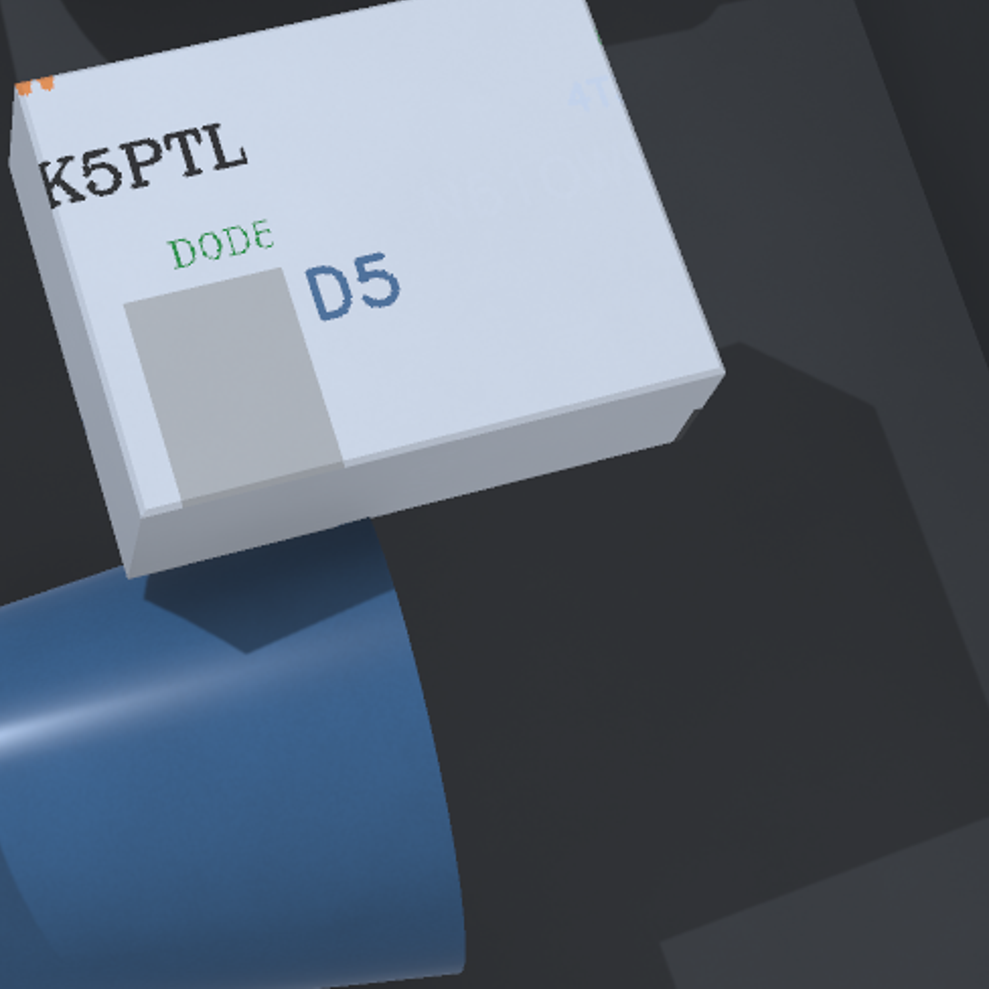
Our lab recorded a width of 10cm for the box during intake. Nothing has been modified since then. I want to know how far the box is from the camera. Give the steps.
Actual span = 10.0 cm (as stated)
Edges: (60, 334), (653, 184)
Span in the image = √((653 - 60)² + (334 - 184)²) = 612 px
Focal length ≈ 3020 px
Depth = focal length × actual span / span in the image = 3020 × 10.0 / 612 = 49.3 cm
